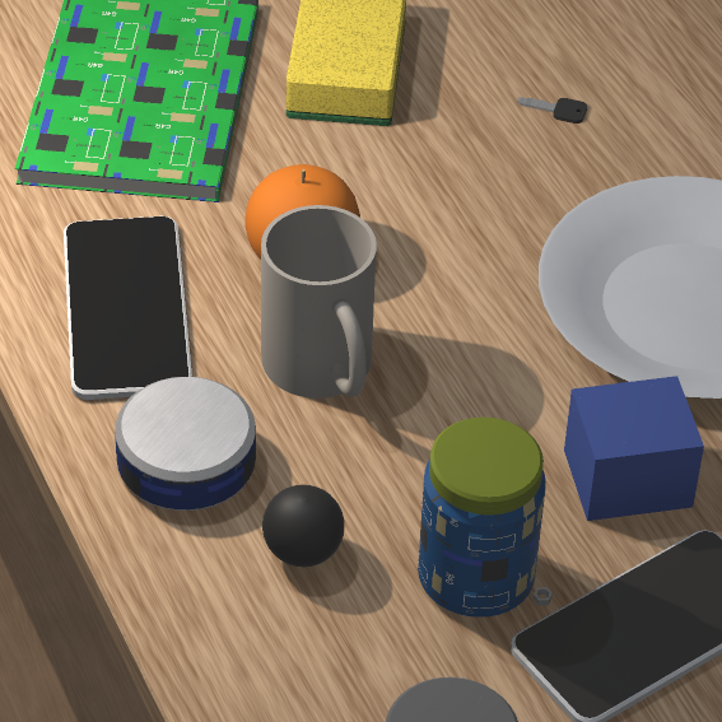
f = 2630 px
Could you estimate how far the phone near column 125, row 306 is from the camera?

169cm

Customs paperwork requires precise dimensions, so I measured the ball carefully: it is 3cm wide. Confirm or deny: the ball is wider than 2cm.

yes

